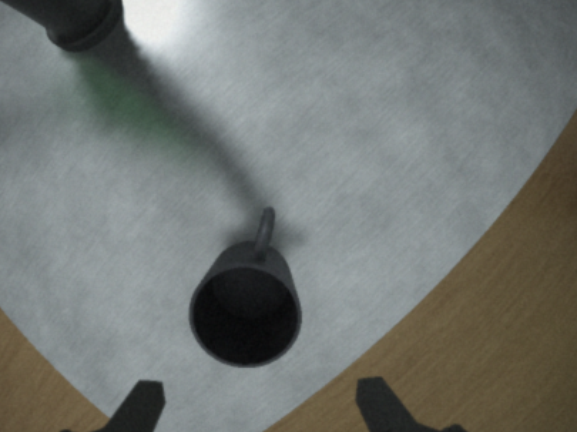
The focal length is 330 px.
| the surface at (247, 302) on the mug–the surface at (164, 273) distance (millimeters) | 86 |
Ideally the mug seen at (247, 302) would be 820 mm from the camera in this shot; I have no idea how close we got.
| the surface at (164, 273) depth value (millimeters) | 301 |
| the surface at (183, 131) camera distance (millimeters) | 293 |
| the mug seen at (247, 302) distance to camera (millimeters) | 305 |
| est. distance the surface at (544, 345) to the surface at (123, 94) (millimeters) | 1986 |
